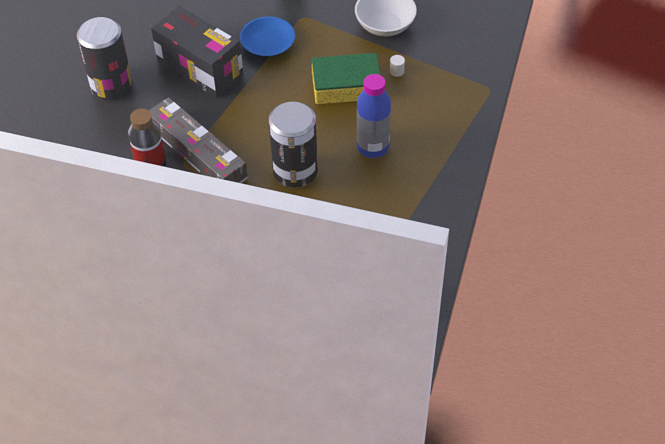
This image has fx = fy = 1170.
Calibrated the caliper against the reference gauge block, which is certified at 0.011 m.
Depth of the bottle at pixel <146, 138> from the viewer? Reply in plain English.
Relative to the camera, the bottle at pixel <146, 138> sits at a depth of 1.668 m.

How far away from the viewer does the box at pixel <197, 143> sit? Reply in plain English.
The z-distance from the camera to the box at pixel <197, 143> is 1.717 m.

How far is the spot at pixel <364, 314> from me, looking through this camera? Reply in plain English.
The spot at pixel <364, 314> sits 1.212 m from the camera.

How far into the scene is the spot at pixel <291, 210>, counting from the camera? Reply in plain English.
The camera is separated from the spot at pixel <291, 210> by 1.104 m.

